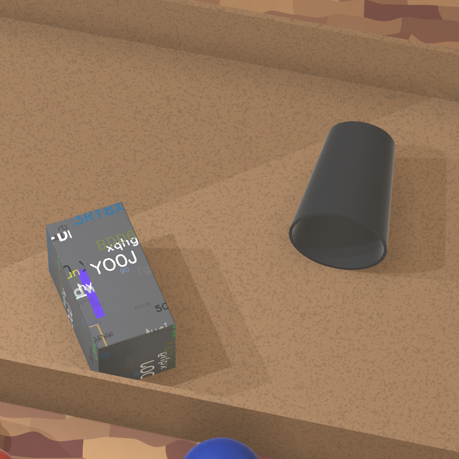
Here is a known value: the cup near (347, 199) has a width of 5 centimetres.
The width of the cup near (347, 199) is 5 centimetres.
